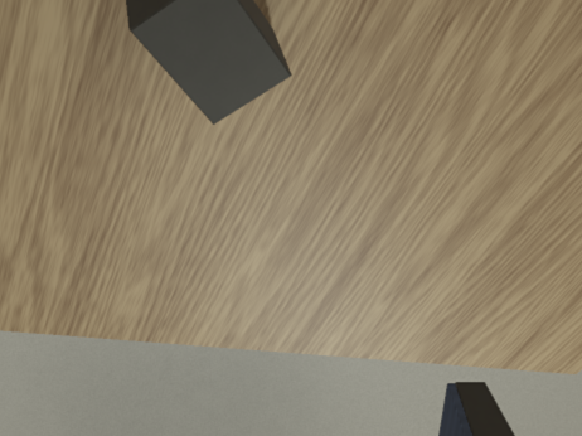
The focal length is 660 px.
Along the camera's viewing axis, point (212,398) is 224.5 centimetres out.
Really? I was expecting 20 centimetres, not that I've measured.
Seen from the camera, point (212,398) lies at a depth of 224.5 centimetres.
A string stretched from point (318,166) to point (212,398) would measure 199.7 centimetres.
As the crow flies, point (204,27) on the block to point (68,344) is 177.7 centimetres.
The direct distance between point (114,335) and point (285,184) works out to 16.3 centimetres.
